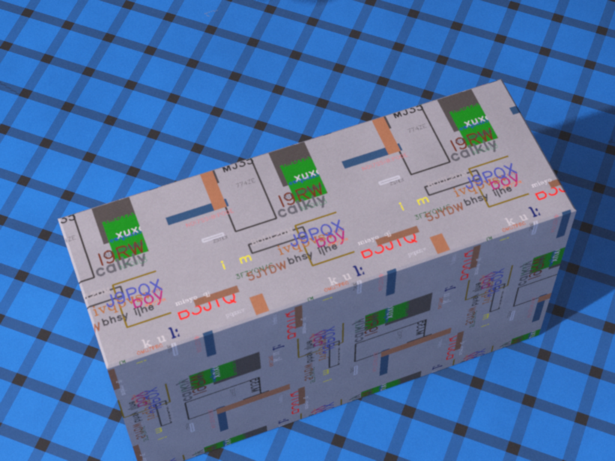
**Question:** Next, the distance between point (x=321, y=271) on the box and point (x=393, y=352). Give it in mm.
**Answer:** 67

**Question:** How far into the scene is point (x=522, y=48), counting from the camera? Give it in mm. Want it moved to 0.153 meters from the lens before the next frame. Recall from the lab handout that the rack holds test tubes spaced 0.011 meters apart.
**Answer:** 600

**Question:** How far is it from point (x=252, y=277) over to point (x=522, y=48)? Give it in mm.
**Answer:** 224

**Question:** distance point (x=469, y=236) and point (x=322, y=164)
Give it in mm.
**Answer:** 56

